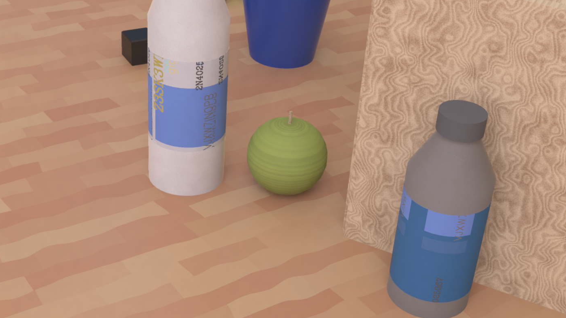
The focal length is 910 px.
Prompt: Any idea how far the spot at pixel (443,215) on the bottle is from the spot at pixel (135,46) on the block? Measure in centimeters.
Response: 42.6

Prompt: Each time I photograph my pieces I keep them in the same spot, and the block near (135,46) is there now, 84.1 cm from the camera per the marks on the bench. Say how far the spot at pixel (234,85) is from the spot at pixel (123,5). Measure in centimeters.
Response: 21

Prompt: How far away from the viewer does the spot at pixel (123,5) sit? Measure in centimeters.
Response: 97.2

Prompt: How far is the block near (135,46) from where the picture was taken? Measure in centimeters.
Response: 84.1

